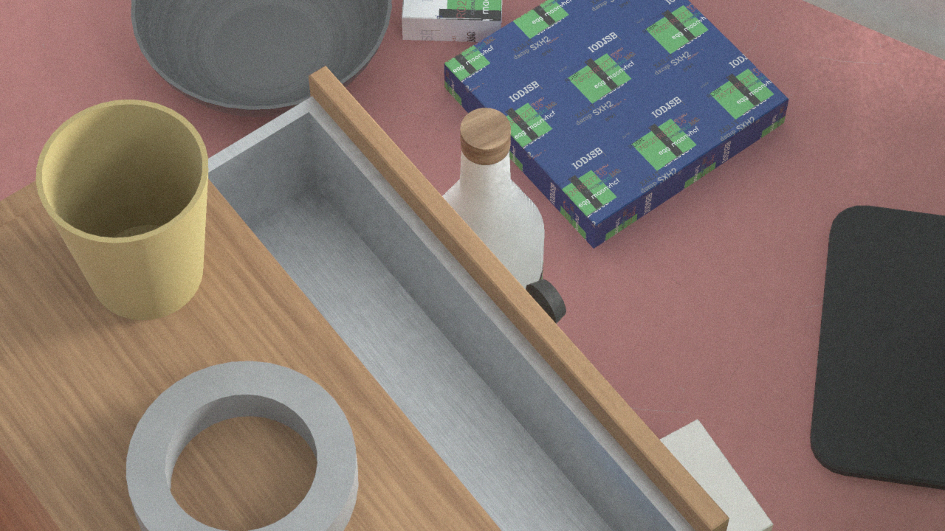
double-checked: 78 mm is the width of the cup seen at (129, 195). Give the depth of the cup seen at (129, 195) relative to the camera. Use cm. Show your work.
True size = 7.8 cm (given)
Edges: (46, 209), (205, 209)
Size in the image = 205 − 46 = 159 px
Focal length ≈ 2270 px
Distance = focal length × true size / size in the image = 2270 × 7.8 / 159 = 111.4 cm
